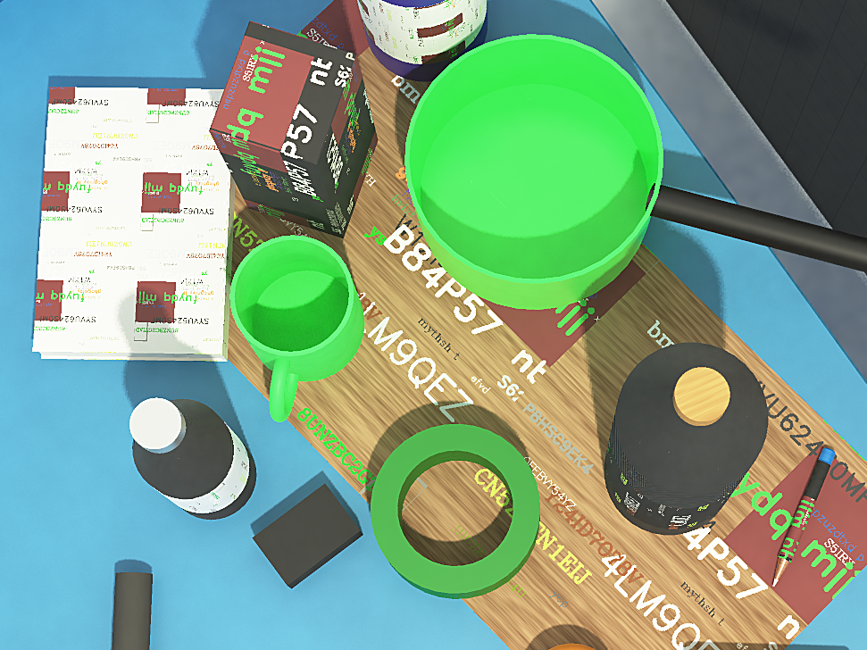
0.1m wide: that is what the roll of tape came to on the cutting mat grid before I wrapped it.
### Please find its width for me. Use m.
0.1

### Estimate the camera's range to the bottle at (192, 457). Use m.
1.2

